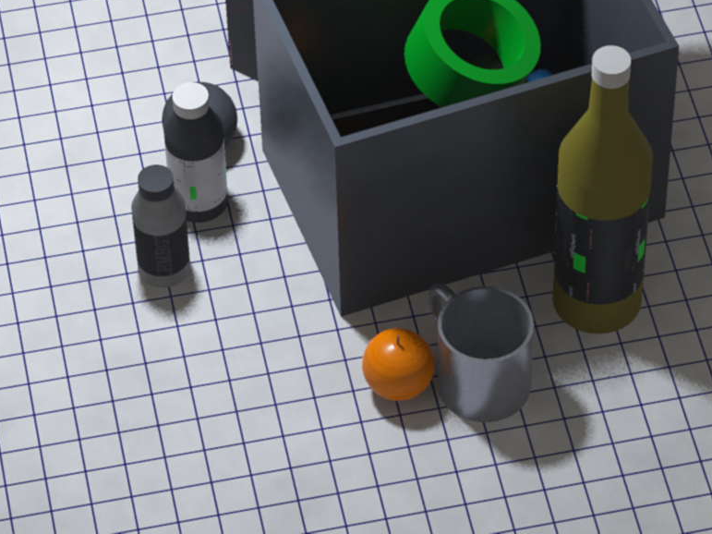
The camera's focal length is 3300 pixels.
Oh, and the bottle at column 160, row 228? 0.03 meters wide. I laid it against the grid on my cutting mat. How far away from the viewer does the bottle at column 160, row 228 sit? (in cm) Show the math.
Physical size = 3.0 cm (your figure)
Opposite edges: (133, 228), (185, 223)
Size in pixels = √((185 − 133)² + (228 − 223)²) = 52 px
Distance = focal length × physical size / size in pixels = 3300 × 3.0 / 52 = 190.4 cm
